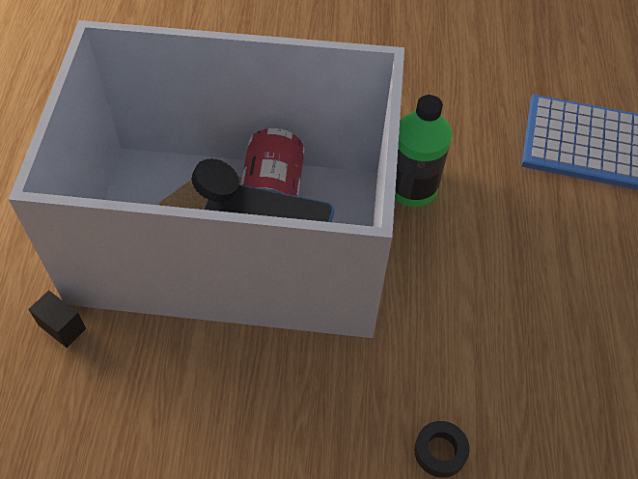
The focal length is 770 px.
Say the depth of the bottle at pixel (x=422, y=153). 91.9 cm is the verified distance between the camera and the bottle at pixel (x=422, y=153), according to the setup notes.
91.9 cm.
